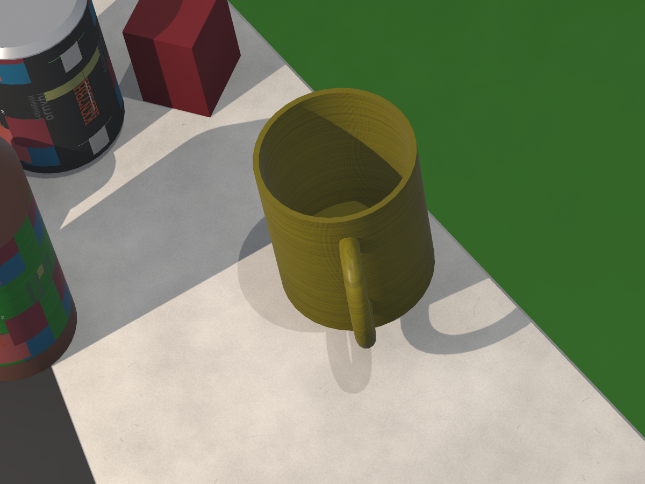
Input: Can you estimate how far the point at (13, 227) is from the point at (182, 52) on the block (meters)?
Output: 0.17 m
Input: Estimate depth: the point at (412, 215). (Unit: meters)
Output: 1.28 m
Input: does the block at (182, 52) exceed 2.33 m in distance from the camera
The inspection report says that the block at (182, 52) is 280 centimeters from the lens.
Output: yes
